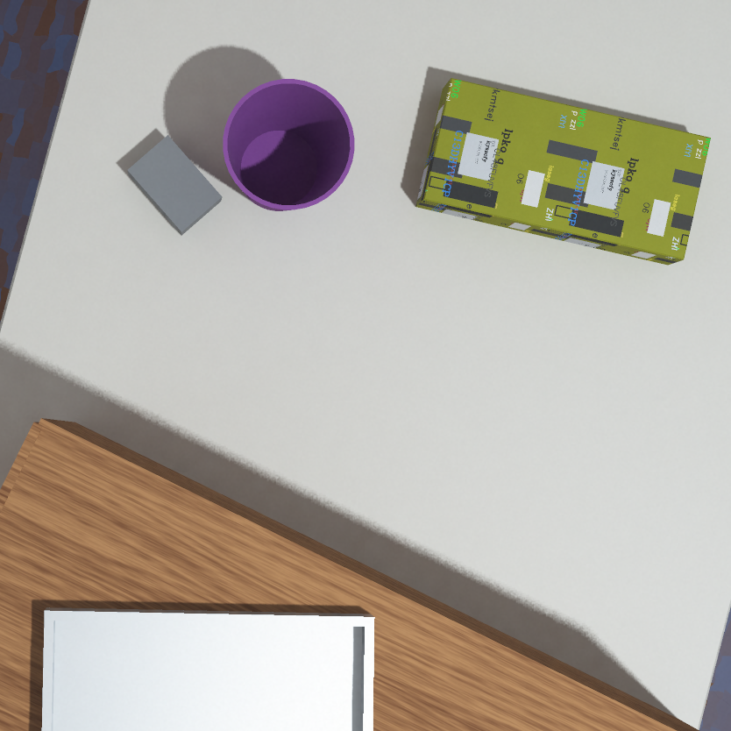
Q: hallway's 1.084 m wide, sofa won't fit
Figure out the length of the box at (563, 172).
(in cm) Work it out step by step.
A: Depth: about 114.8 cm
Edges: (431, 141), (696, 202)
Size in the image = sqrt((696 - 431)^2 + (202 - 141)^2) = 272 px
Focal length: about 1660 px
True size = depth * size in the image / focal length = 114.8 * 272 / 1660 = 18.8 cm
